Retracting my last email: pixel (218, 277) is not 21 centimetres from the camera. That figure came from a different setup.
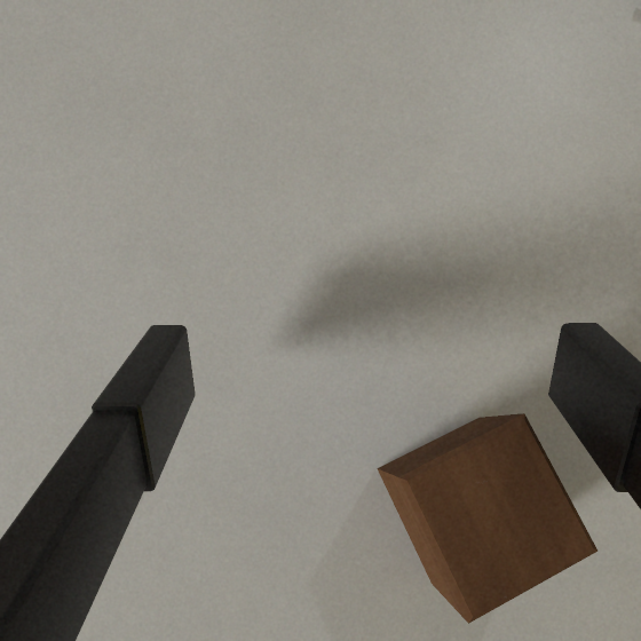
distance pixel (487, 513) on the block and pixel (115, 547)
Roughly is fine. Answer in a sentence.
Measured in 3D, the distance from pixel (487, 513) on the block to pixel (115, 547) is 8 centimetres.

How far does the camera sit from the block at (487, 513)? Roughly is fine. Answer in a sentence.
The block at (487, 513) has a depth from the camera of 12 centimetres.

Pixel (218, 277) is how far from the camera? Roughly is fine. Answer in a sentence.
The camera depth at pixel (218, 277) is 17 centimetres.

